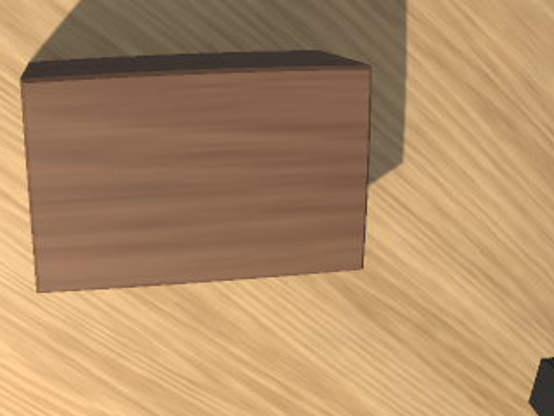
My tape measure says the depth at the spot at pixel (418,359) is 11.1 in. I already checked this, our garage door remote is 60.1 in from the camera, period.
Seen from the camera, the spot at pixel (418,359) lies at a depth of 11.1 in.
